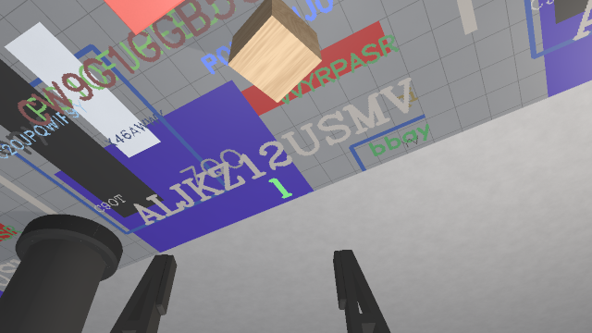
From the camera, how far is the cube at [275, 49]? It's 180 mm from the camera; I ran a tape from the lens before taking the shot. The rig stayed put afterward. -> 180 mm
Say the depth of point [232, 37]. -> 208 mm
